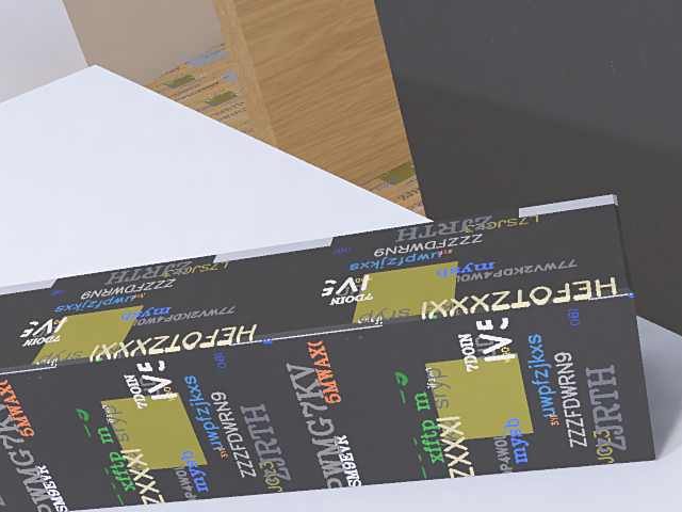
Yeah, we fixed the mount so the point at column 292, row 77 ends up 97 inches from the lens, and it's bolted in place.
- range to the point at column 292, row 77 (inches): 97
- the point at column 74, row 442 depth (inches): 10.1
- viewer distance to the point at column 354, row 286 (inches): 9.4
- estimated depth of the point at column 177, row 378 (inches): 9.4
